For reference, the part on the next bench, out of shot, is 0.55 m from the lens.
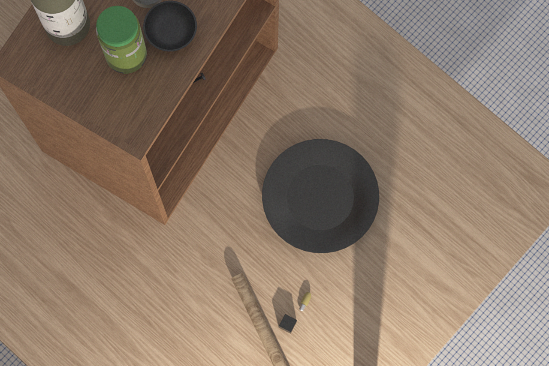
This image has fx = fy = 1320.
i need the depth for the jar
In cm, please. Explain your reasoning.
Physical size ≈ 6.7 cm
Edge pixels: (101, 46), (141, 32)
Size in the image = √((141 − 101)² + (46 − 32)²) = 42 px
Depth = focal length × physical size / size in the image = 1320 × 6.7 / 42 = 210.6 cm
